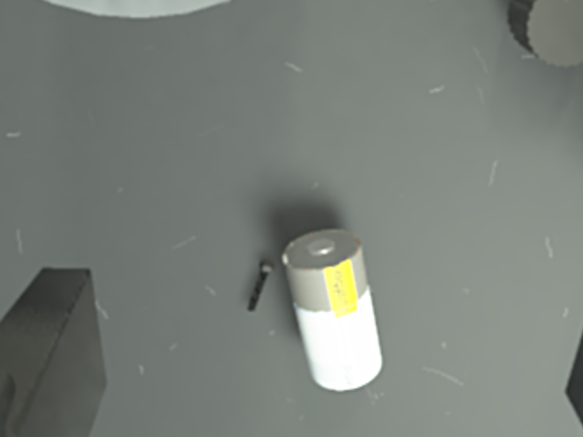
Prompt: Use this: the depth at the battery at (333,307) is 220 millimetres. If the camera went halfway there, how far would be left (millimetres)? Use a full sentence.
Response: It works out to 110 millimetres.

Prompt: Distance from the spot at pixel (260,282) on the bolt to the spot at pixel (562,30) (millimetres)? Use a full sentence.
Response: Measured point to point, the spot at pixel (260,282) on the bolt and the spot at pixel (562,30) are 124 millimetres apart.

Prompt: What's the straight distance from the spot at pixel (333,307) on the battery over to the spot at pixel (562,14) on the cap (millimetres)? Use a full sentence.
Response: The spot at pixel (333,307) on the battery and the spot at pixel (562,14) on the cap are 108 millimetres apart.

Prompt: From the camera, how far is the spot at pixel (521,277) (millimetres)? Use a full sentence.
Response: The camera is separated from the spot at pixel (521,277) by 248 millimetres.

